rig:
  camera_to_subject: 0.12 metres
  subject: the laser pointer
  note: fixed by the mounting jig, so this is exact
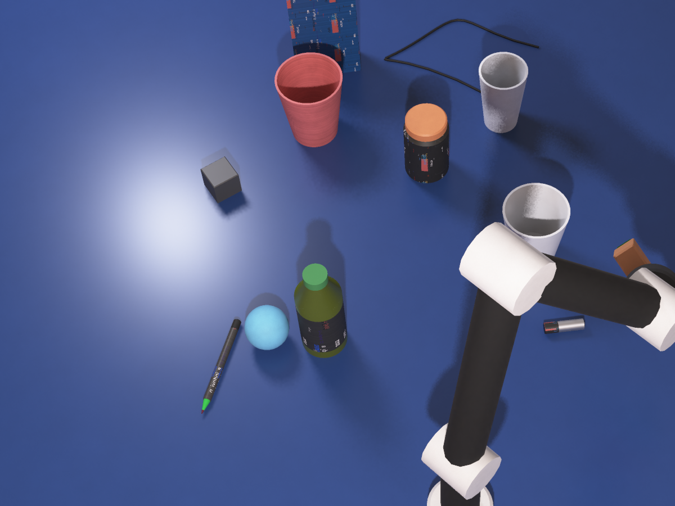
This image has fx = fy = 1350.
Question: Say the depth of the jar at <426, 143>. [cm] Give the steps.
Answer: Actual size ≈ 5.9 cm
Edge pixels: (404, 143), (448, 143)
Size in the image = 448 − 404 = 44 px
Distance = focal length × actual size ÷ size in the image = 1350 × 5.9 ÷ 44 = 181.0 cm
